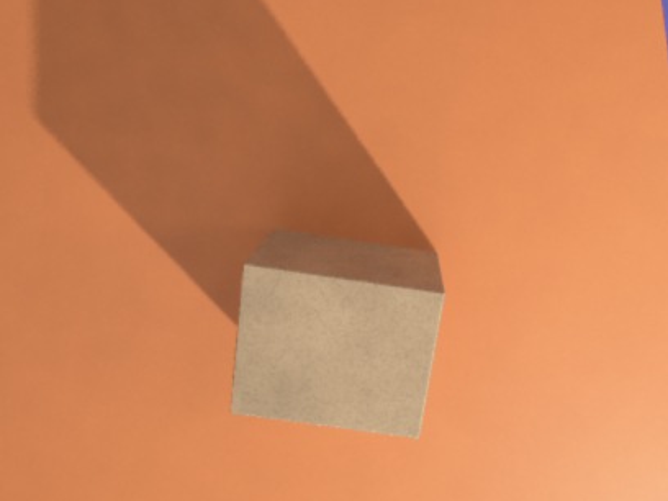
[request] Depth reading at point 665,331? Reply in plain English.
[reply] It's 45.3 cm away.
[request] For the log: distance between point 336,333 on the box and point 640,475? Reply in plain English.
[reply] Roughly 28.5 cm.
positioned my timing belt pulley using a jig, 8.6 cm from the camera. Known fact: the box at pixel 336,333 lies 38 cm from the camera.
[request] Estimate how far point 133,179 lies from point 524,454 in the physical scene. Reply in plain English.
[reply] I get 34.7 cm.
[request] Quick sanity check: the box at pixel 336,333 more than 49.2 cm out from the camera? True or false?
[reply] False.
